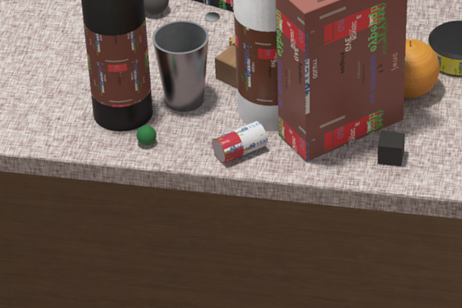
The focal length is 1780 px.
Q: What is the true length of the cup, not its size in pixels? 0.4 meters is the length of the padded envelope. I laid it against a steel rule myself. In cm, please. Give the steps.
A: Depth ≈ 226.7 cm
Endpoints: (180, 21), (180, 111)
Span in pixels = 111 − 21 = 90 px
Real span = depth × span in pixels / focal length = 226.7 × 90 / 1780 = 11.5 cm
